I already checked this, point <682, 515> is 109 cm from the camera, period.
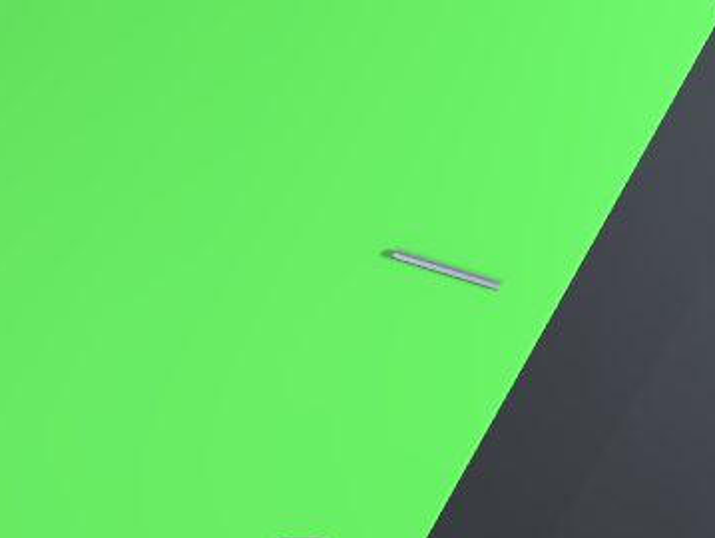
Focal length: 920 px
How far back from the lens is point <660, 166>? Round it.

Depth: 100 cm.

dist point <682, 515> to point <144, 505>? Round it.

It comes to 85 cm.

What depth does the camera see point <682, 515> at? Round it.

That's 109 cm.

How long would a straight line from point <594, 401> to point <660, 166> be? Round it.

28 cm

